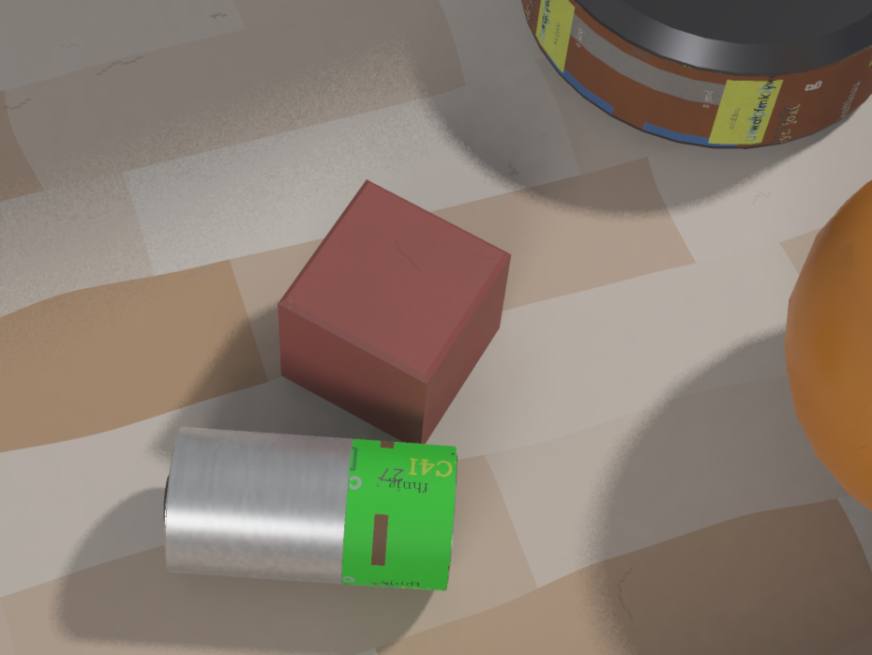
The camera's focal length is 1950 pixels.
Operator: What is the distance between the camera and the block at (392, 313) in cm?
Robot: 35.1
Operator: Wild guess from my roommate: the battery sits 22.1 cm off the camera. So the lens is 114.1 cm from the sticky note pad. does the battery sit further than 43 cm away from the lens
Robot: no
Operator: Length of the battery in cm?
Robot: 5
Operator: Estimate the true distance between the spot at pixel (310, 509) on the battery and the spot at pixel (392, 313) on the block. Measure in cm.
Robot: 3.8
